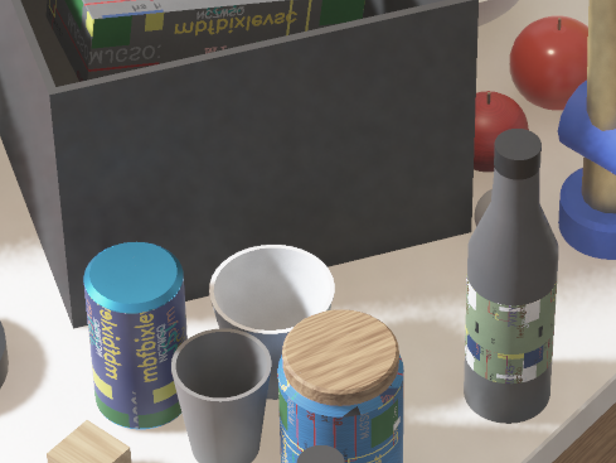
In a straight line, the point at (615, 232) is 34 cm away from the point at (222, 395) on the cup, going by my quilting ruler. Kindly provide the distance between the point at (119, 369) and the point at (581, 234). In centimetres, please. 39
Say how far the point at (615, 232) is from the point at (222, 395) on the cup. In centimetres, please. 34
